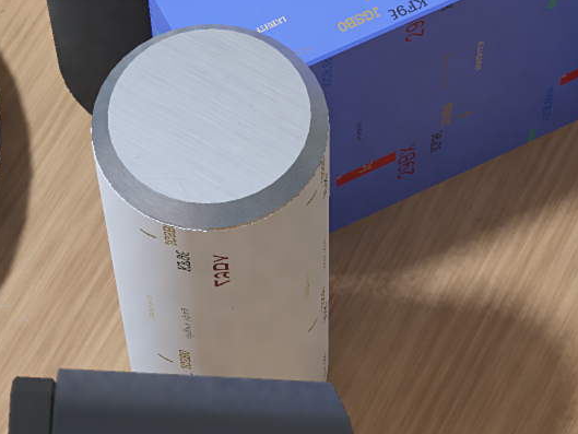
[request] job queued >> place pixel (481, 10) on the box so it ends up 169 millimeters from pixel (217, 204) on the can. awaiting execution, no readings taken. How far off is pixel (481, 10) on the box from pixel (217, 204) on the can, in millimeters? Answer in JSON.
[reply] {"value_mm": 116}
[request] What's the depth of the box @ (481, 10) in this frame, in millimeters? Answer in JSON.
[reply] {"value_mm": 583}
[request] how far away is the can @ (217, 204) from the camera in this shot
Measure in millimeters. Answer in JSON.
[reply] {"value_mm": 500}
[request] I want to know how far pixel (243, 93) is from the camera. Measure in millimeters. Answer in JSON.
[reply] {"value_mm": 513}
